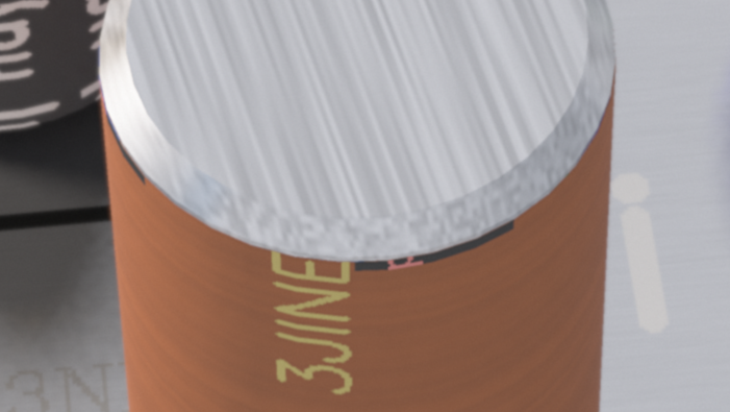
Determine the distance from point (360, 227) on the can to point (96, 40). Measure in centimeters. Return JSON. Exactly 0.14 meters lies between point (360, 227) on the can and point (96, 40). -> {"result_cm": 14}
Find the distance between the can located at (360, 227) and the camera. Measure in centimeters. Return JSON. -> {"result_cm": 65.1}
